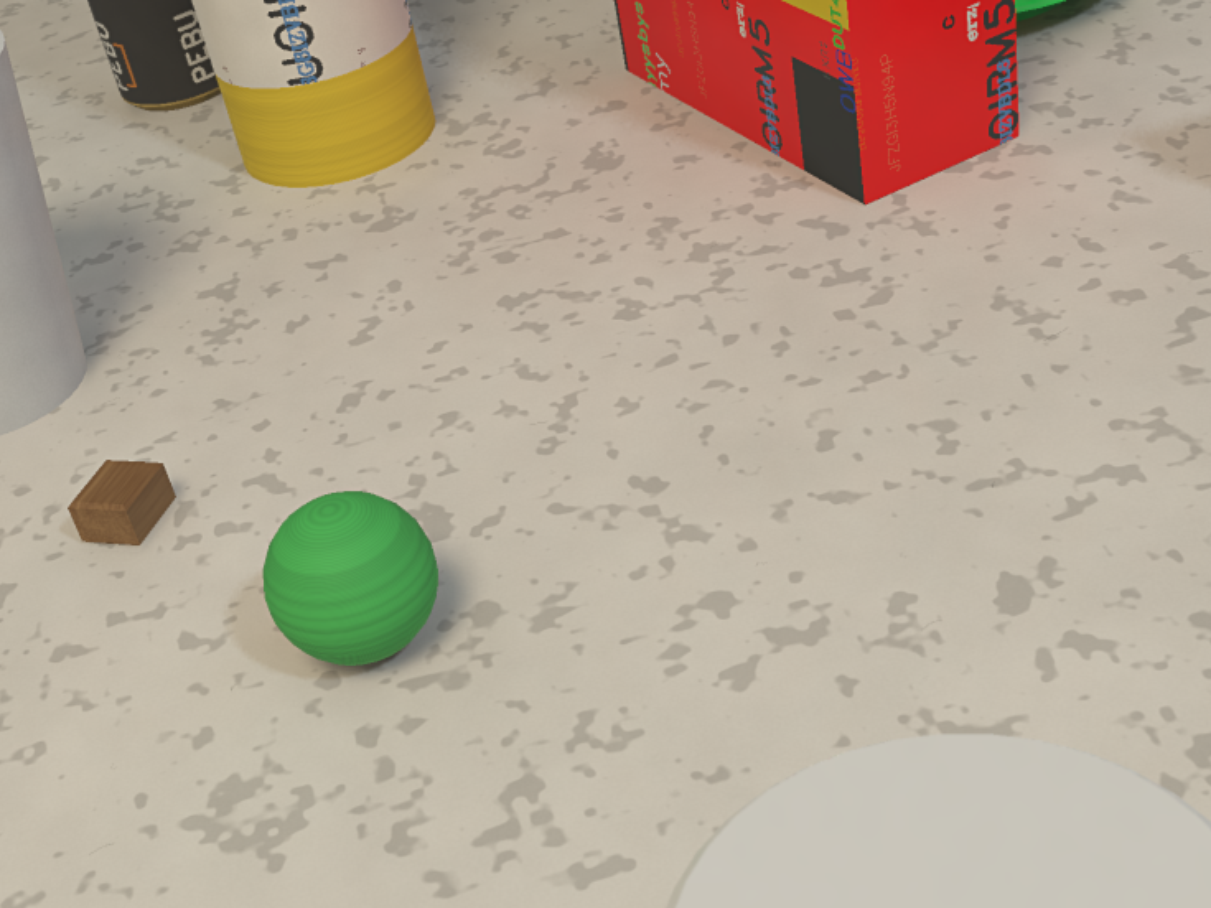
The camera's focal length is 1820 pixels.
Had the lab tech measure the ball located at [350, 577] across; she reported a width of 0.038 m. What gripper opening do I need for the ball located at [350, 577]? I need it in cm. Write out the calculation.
Real size ≈ 3.8 cm (as stated)
There's nothing to calculate: the width is 3.8 cm.
